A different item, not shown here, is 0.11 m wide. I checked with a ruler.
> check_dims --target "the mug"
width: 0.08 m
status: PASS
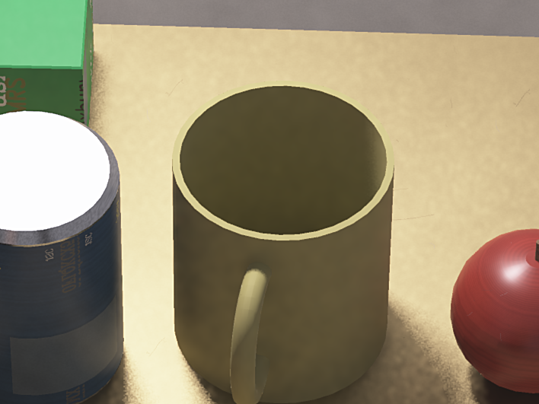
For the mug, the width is 0.08 m.
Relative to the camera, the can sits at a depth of 1.52 m.
